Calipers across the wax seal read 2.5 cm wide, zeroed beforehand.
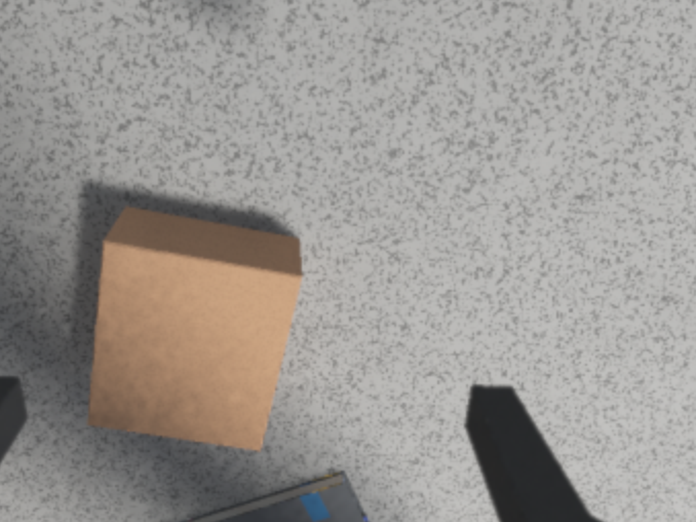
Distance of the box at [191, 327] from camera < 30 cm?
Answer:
yep
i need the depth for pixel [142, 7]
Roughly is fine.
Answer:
Roughly 23 cm from the viewpoint.
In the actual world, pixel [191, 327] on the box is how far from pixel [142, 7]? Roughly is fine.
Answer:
Just about 13 cm.
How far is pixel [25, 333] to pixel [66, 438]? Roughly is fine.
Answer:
7 cm
